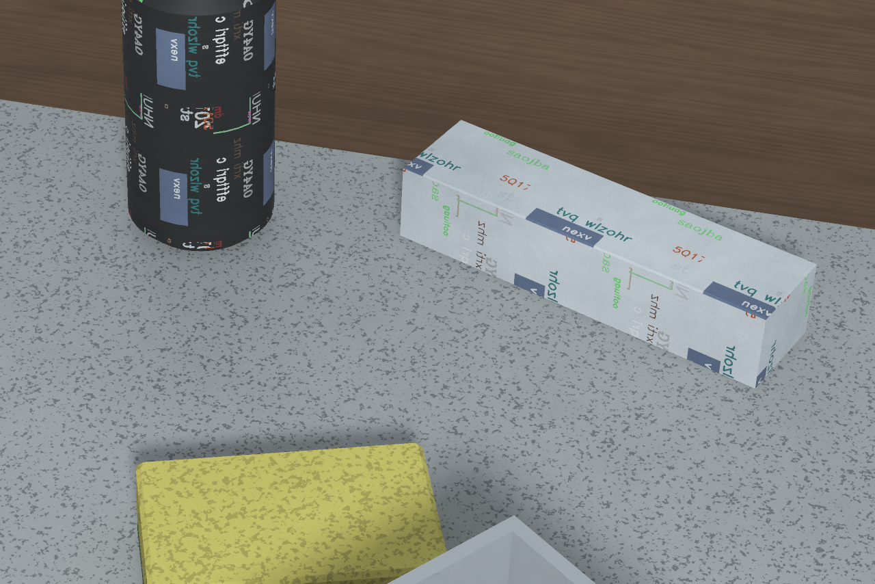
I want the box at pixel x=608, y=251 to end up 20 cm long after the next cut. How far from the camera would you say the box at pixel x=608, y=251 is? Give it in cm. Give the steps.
True span ≈ 19.0 cm
Edges: (403, 170), (803, 333)
Span in pixels = √((803 − 403)² + (333 − 170)²) = 432 px
Focal length ≈ 2660 px
Distance from the camera = focal length × true span / span in pixels = 2660 × 19.0 / 432 = 117.0 cm
